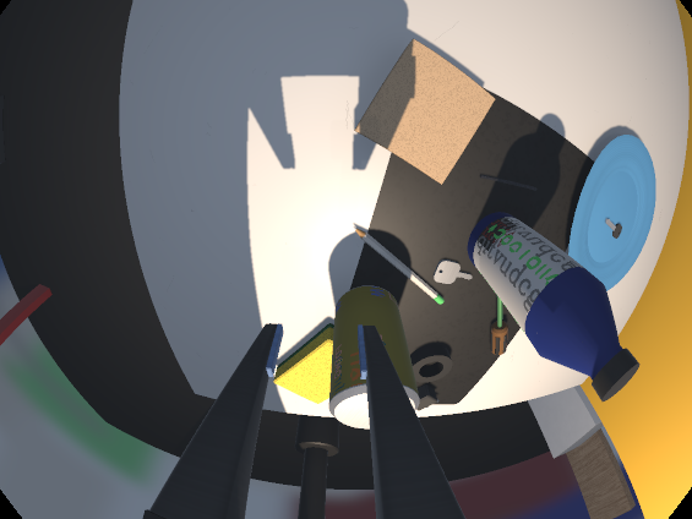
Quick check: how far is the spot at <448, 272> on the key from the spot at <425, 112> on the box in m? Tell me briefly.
Just about 0.154 m.
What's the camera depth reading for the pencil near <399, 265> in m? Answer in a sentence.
Its depth is about 0.238 m.
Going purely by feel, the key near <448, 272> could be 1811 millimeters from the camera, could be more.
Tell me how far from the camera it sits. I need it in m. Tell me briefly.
Roughly 0.246 m.
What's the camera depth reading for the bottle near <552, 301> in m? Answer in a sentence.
I'd estimate 0.119 m.
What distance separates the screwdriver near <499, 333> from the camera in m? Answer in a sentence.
That's 0.265 m.
